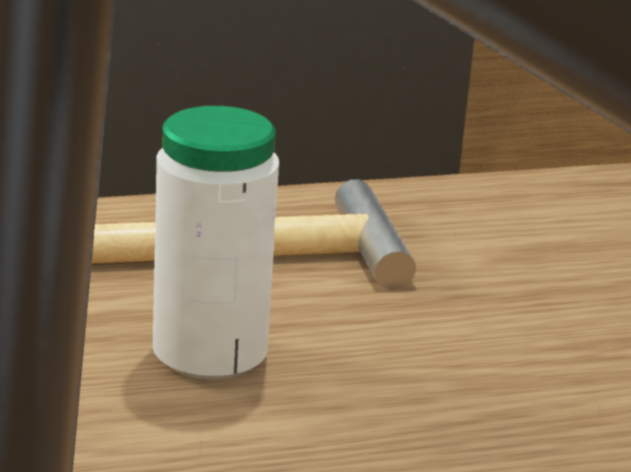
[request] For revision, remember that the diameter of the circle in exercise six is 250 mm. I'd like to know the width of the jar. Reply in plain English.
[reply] In reality, the jar is 65 mm wide.
